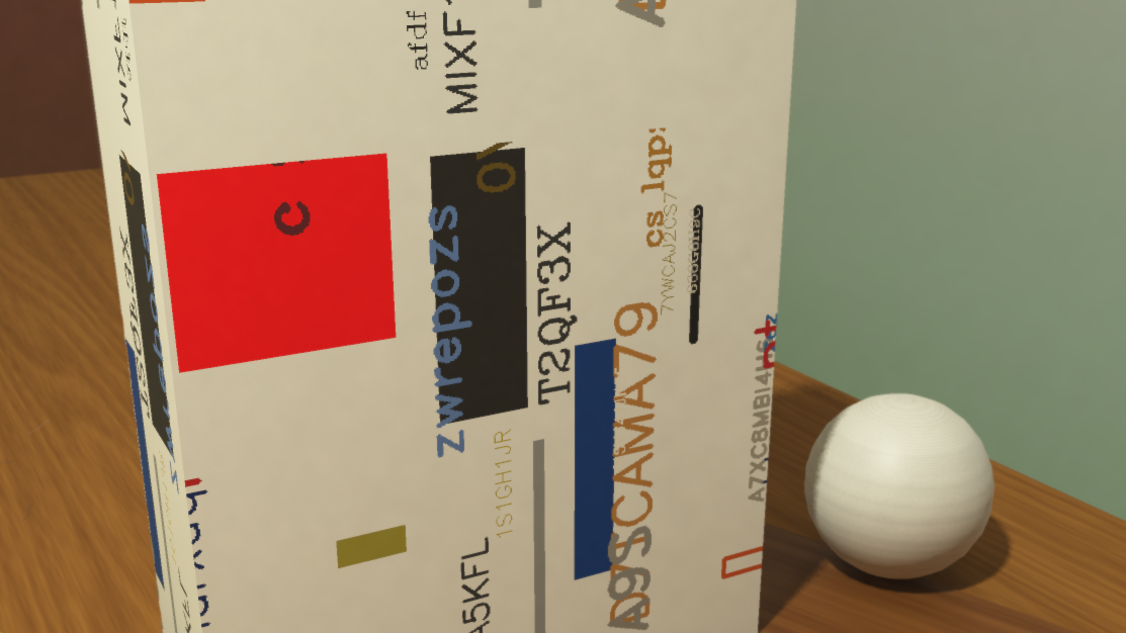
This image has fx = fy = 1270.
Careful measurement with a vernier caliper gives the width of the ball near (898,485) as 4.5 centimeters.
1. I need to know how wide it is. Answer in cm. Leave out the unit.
4.5
